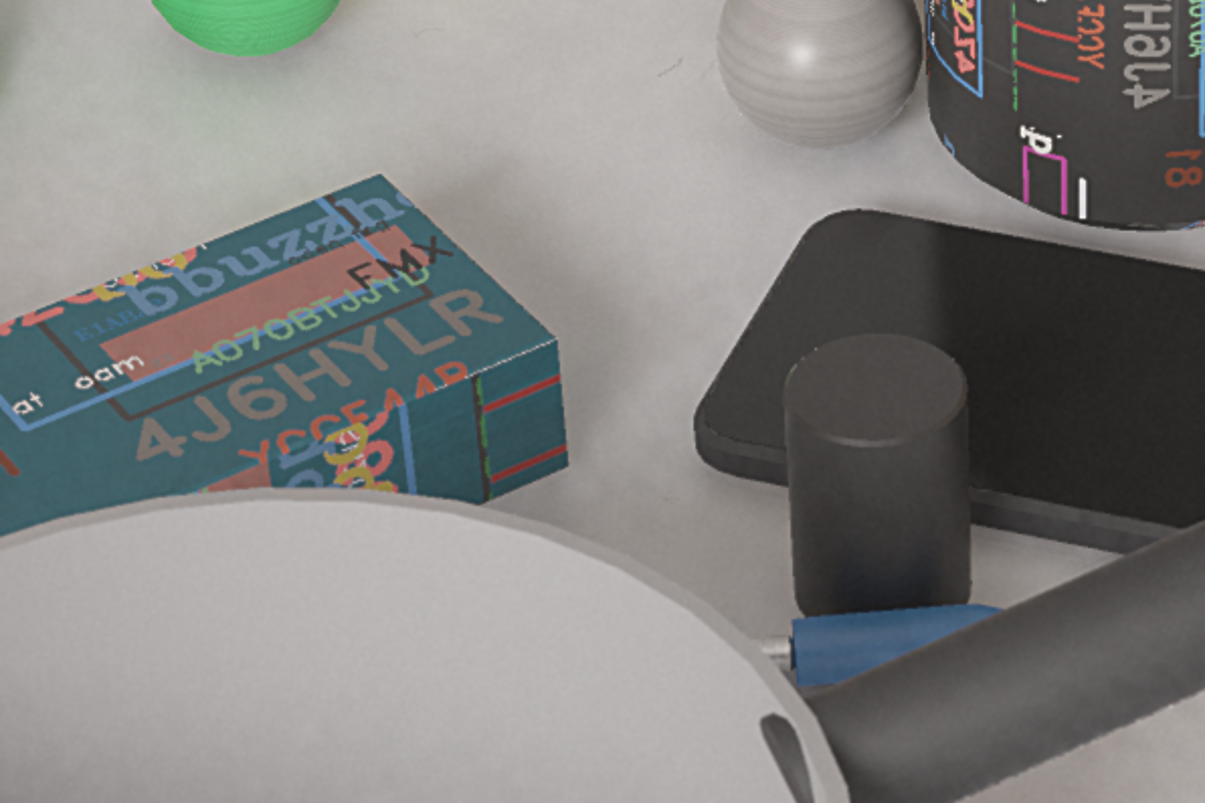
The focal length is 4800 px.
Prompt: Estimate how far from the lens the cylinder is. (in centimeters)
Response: approximately 78.9 centimetres

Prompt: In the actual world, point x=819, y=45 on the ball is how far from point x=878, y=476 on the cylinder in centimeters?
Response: approximately 13.8 centimetres

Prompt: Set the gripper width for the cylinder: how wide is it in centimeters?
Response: approximately 3 centimetres

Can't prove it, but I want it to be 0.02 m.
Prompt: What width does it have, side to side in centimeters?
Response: approximately 3 centimetres

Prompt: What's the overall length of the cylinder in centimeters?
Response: approximately 4.6 centimetres

